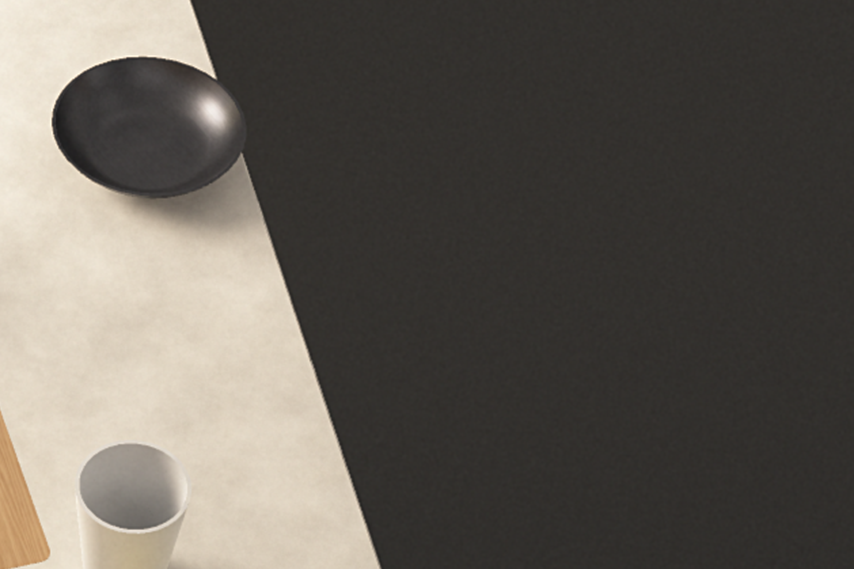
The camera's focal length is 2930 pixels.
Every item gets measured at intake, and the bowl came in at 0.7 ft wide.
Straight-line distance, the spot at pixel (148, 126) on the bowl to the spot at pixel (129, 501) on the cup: 1.9 ft.
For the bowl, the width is 0.7 ft.
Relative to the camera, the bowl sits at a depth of 10.8 ft.
